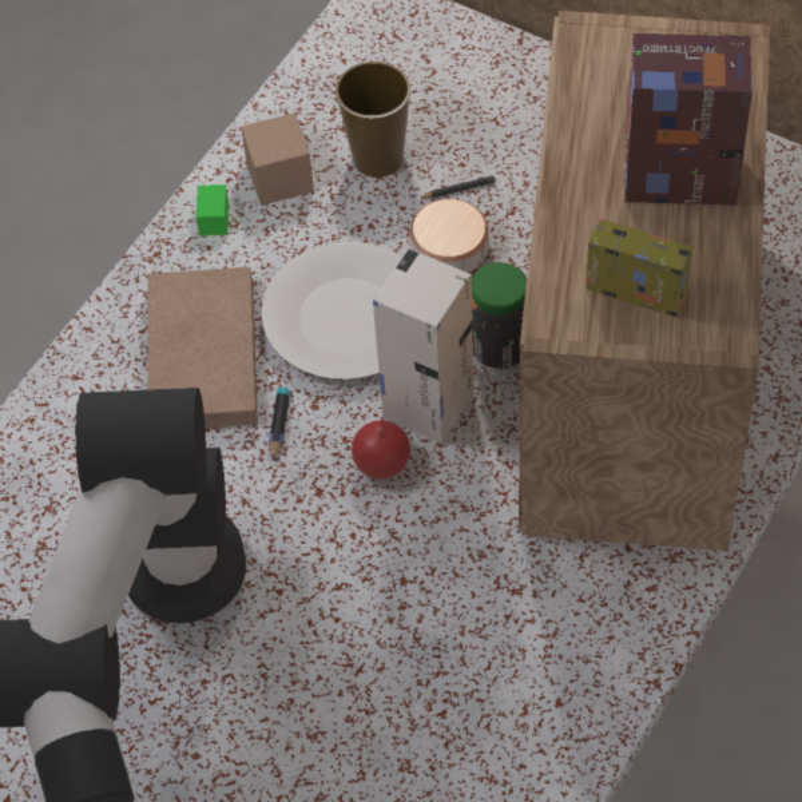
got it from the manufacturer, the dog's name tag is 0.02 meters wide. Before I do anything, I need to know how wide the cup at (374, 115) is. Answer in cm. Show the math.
Distance from the camera ≈ 236.5 cm
Edge pixels: (342, 119), (407, 119)
Apparent span = 407 − 342 = 65 px
Focal length ≈ 2200 px
Physical span = distance from the camera × apparent span ÷ focal length = 236.5 × 65 ÷ 2200 = 7.0 cm
